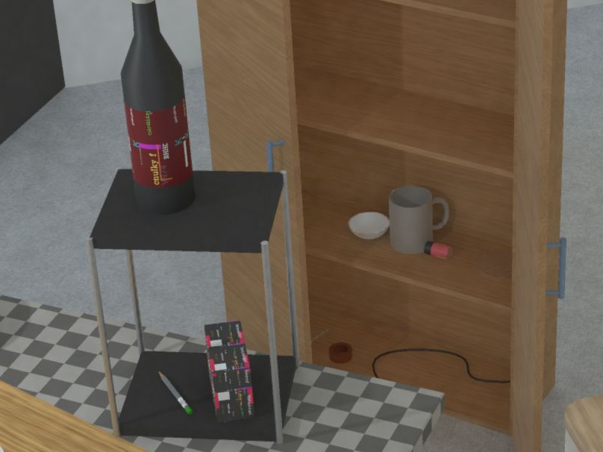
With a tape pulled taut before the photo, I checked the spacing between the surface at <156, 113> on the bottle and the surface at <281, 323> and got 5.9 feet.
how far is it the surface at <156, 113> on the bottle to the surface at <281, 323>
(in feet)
5.9 feet
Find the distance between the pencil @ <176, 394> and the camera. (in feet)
10.6 feet
